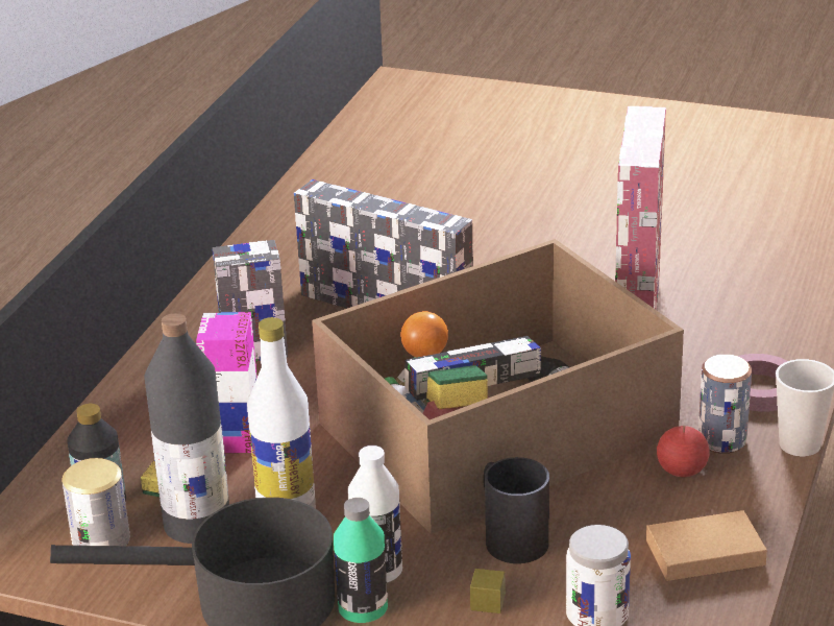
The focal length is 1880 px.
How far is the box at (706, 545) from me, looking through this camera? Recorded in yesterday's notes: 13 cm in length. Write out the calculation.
Real size ~ 13.0 cm (from the question)
Opposite edges: (653, 553), (758, 537)
Size in pixels = sqrt((758 - 653)**2 + (553 - 537)**2) = 106 px
Depth = focal length * real size / size in pixels = 1880 * 13.0 / 106 = 230.6 cm
